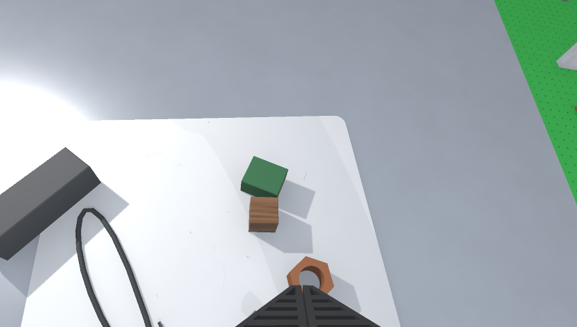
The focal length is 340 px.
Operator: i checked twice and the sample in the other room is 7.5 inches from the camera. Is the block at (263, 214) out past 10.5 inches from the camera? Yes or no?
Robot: yes
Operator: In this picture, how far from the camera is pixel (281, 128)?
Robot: 17 inches or so.
